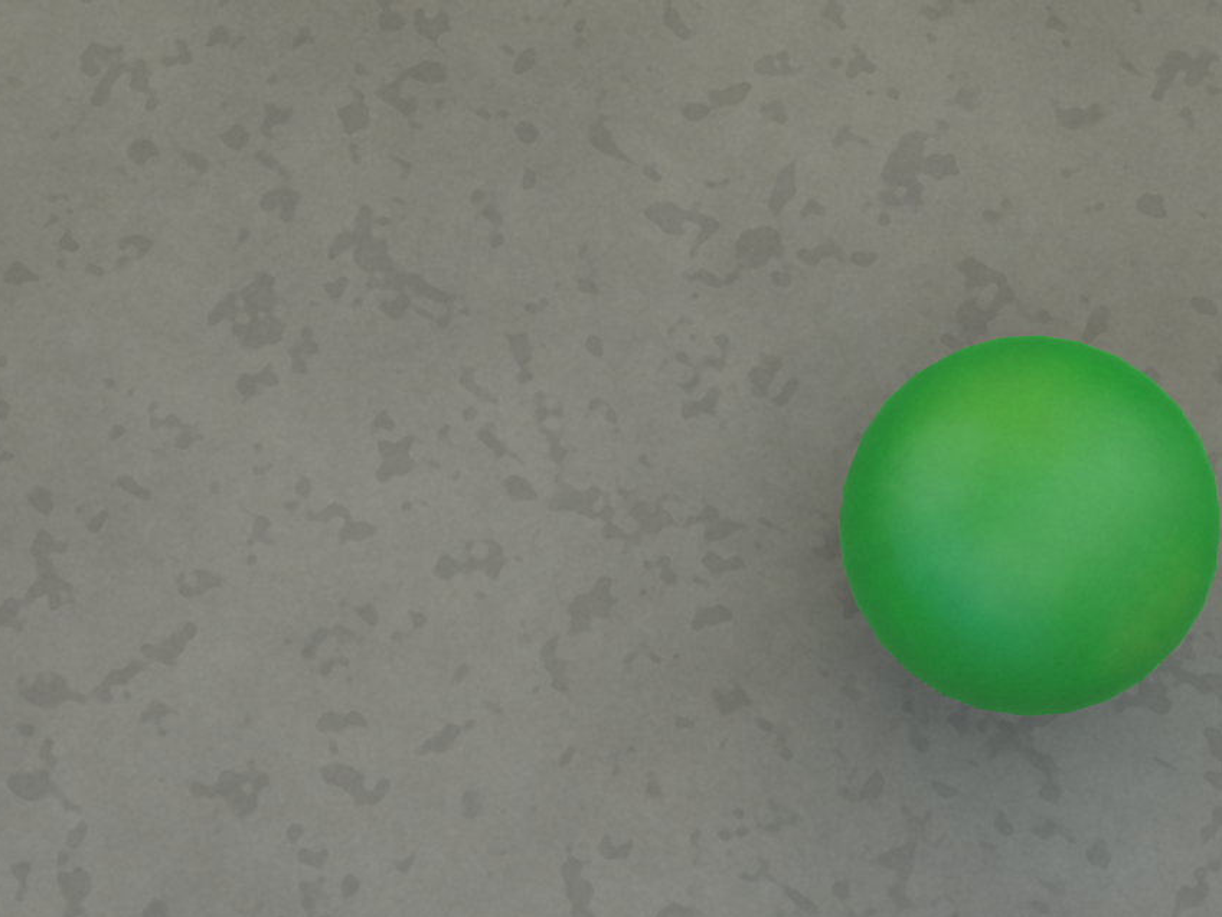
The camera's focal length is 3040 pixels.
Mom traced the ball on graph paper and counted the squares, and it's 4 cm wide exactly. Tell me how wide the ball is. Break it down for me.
Actual size = 4.0 cm (from the question)
Answer: 4.0 cm
